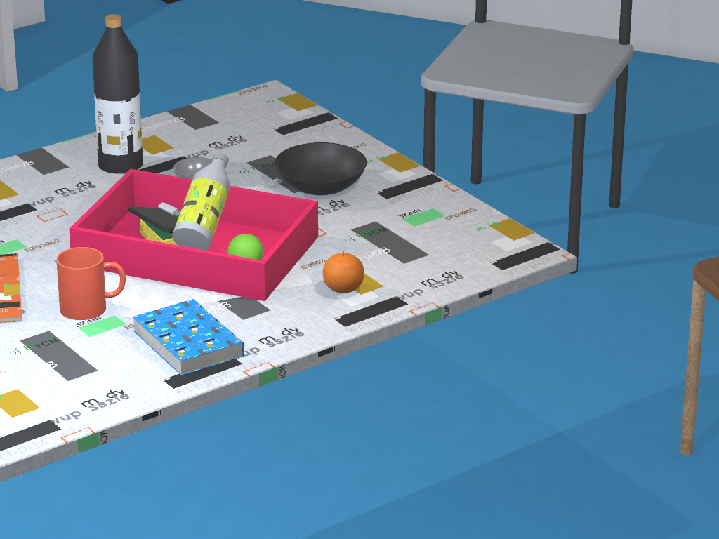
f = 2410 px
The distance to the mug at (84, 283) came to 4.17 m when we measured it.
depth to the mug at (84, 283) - 4.17 m
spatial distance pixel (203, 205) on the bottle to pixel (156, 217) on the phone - 0.13 m
